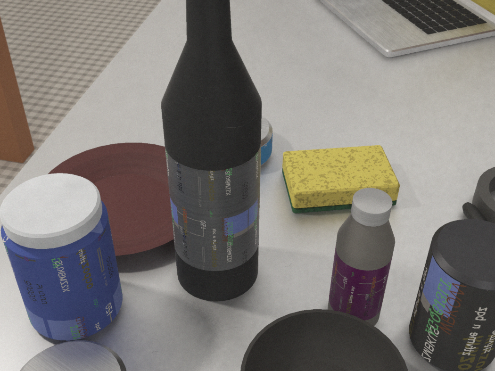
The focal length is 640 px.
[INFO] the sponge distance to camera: 672 mm
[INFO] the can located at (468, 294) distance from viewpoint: 462 mm
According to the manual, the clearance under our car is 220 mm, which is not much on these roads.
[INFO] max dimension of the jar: 139 mm
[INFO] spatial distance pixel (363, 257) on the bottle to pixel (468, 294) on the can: 82 mm
